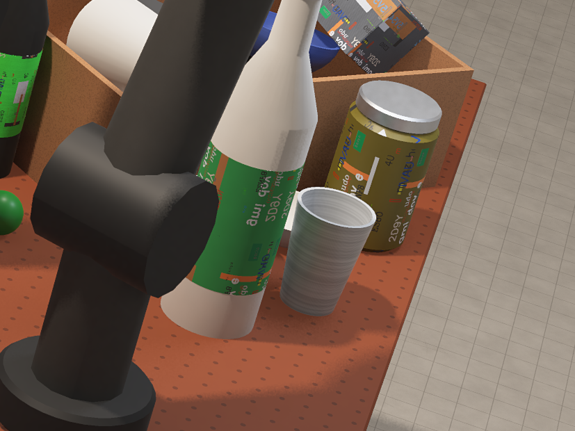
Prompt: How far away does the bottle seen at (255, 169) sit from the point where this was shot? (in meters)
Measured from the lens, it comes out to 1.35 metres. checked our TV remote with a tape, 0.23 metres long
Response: 1.35

